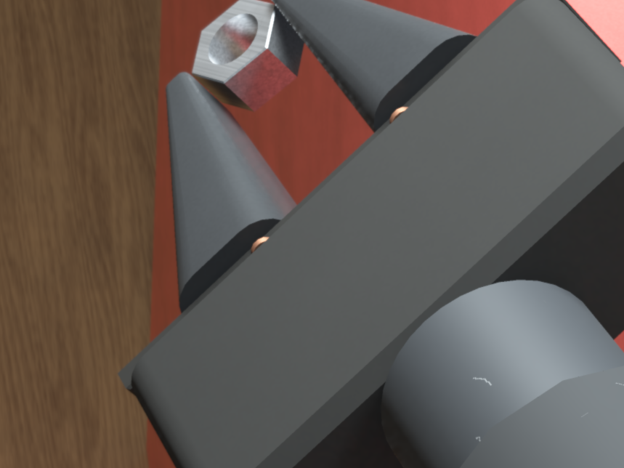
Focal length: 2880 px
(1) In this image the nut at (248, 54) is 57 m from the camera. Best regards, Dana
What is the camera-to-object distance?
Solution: About 57cm, going by the photo. Is 57 m a typo?
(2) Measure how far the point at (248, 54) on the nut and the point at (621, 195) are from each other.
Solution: Around 12cm.
